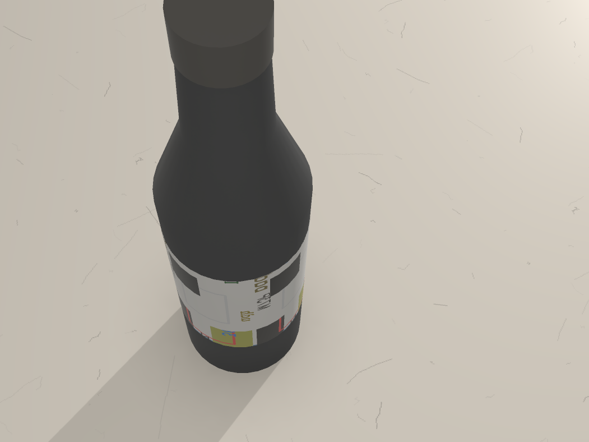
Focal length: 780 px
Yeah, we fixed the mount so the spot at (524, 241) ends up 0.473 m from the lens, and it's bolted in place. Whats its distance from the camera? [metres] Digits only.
0.473
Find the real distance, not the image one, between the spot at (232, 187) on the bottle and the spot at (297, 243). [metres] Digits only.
0.054
